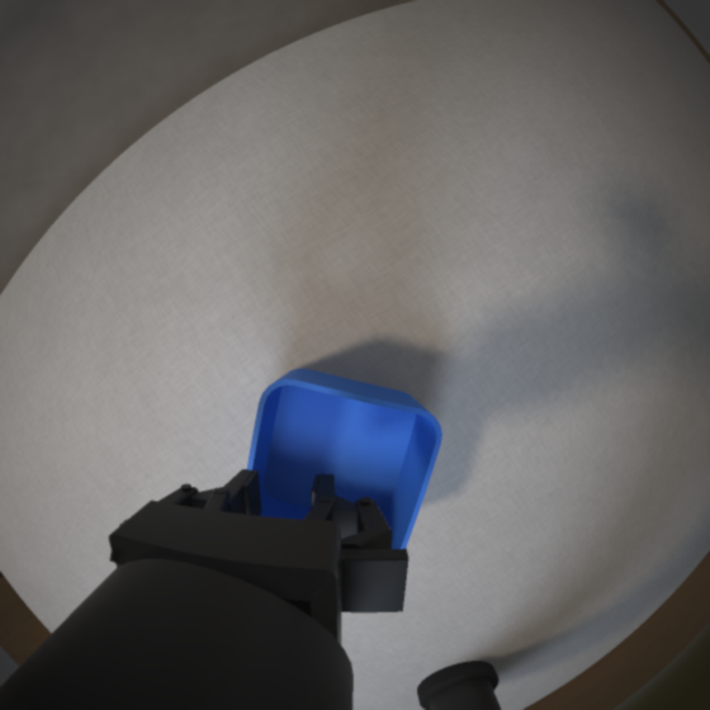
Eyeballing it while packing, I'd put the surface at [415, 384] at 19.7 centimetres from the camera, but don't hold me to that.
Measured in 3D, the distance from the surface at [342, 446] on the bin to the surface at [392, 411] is 4 centimetres.
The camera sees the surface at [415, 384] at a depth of 22.6 centimetres.
